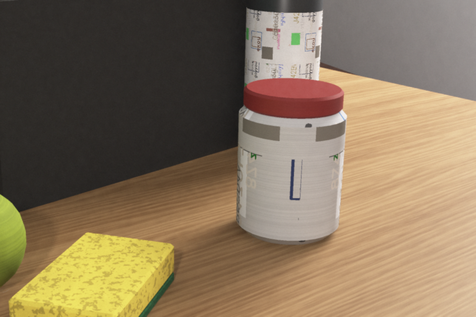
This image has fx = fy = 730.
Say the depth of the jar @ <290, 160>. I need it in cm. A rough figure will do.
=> 52 centimeters
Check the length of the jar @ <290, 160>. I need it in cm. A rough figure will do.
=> 13 centimeters
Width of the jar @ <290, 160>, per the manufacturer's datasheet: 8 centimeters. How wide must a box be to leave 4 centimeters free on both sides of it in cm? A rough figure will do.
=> 16 centimeters
